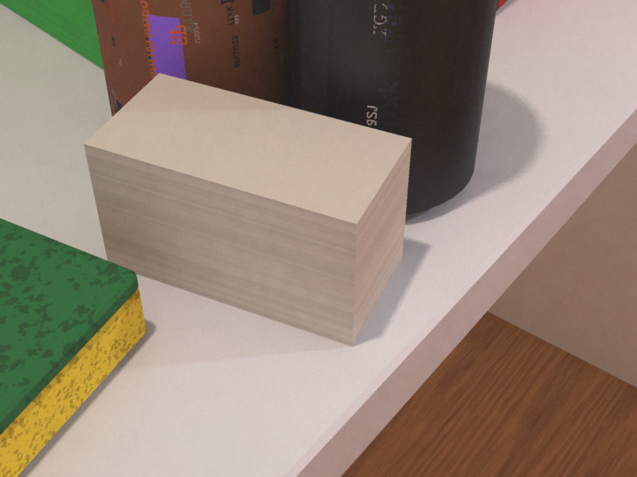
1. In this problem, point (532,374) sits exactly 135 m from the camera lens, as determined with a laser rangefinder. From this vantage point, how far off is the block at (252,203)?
Approx. 28 cm.
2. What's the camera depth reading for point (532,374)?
About 135 cm, going by the photo. Is 135 m a typo?
